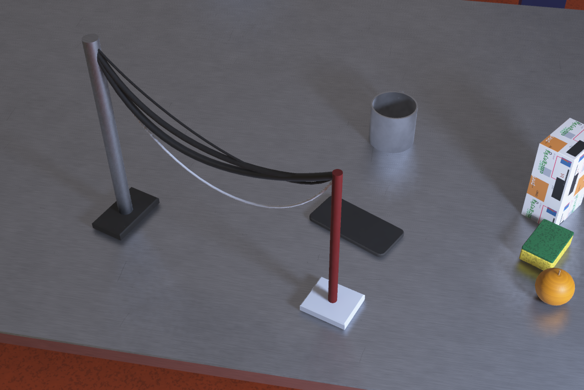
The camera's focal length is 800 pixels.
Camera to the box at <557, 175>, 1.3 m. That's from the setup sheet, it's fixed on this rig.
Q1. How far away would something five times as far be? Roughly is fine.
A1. 6.5 m

